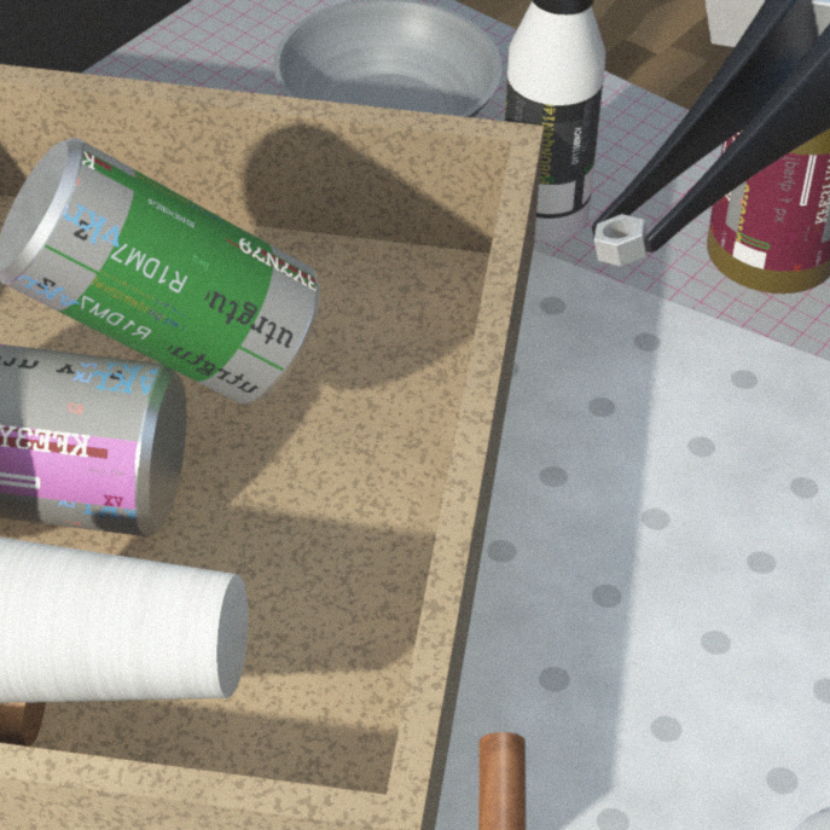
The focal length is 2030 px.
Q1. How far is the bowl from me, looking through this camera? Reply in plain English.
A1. The camera sees the bowl at a depth of 43.8 inches.

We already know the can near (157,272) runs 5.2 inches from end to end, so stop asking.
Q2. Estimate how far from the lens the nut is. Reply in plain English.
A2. The camera sees the nut at a depth of 20.7 inches.

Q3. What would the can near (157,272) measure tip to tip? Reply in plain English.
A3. The overall length of the can near (157,272) works out to 5.2 inches.

